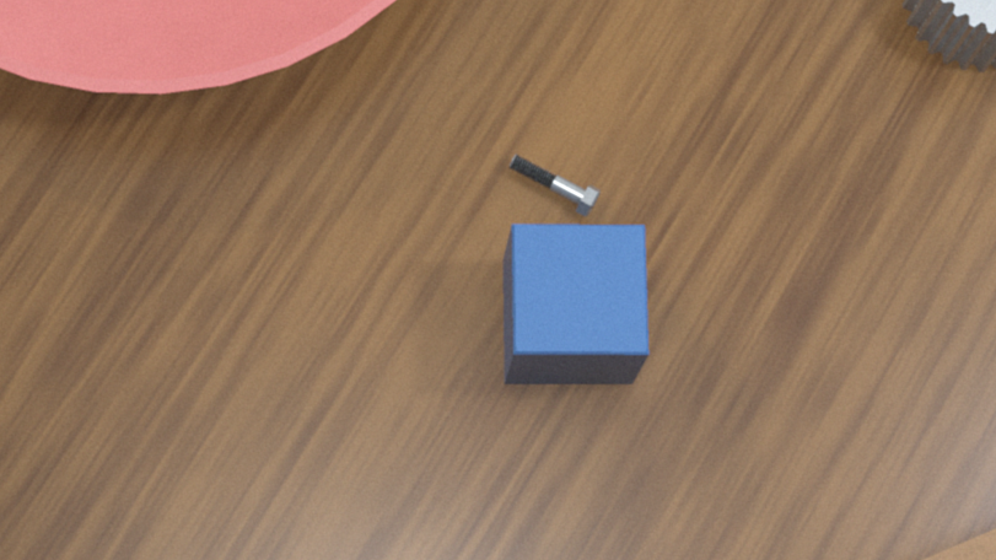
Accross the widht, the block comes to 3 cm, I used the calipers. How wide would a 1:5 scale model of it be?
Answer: Going by the figure you gave, it's 0.6 cm.
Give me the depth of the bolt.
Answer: The camera is 49.9 cm from the bolt.
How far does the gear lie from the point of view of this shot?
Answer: Depth: 49.9 cm.
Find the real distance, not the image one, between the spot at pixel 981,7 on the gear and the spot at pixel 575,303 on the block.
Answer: Straight line: 11.7 cm.
